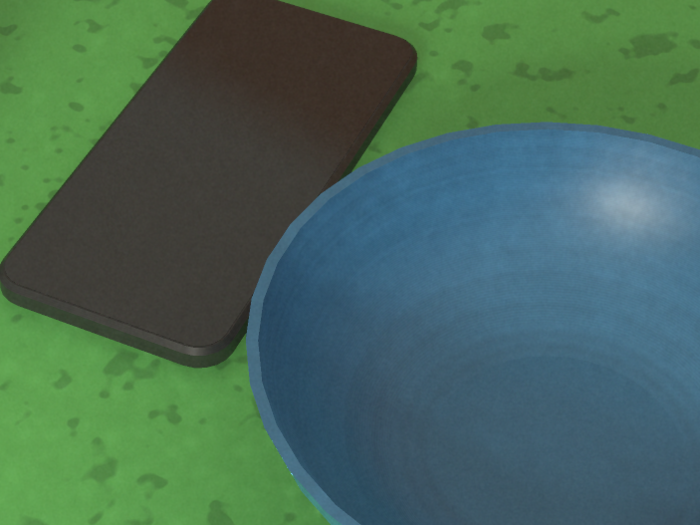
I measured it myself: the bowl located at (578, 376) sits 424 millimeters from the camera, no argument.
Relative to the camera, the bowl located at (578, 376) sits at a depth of 424 millimeters.
